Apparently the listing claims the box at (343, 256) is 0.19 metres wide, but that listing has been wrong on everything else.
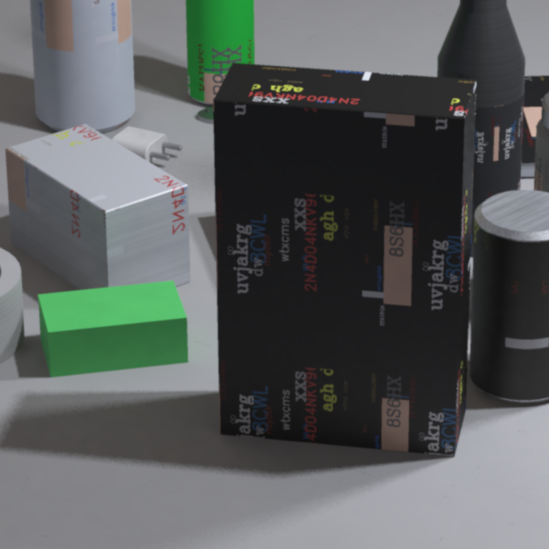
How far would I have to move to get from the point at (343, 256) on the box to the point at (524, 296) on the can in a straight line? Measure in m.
0.13 metres
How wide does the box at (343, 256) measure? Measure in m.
The box at (343, 256): about 0.15 metres.
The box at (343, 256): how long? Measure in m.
Approximately 0.23 metres.
